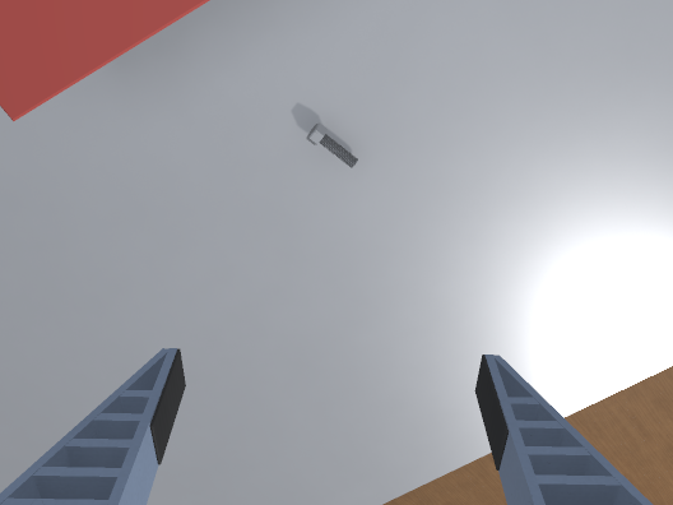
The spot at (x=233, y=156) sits 30.7cm from the camera.
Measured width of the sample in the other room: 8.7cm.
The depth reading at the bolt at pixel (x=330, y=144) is 29.6cm.
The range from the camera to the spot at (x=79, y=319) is 36.1cm.
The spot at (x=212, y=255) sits 33.7cm from the camera.
